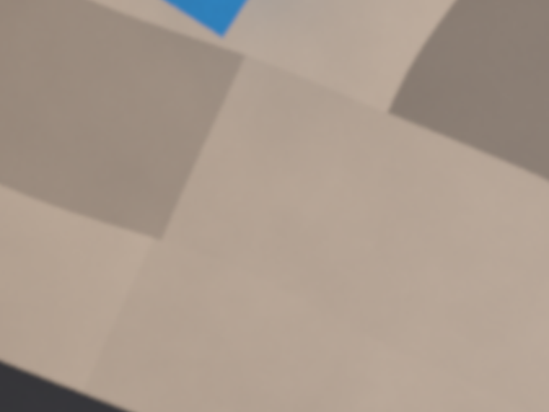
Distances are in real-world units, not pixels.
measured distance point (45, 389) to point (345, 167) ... 4 inches
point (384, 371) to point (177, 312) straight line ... 2 inches
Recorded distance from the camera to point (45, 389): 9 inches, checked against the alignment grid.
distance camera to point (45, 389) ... 9 inches
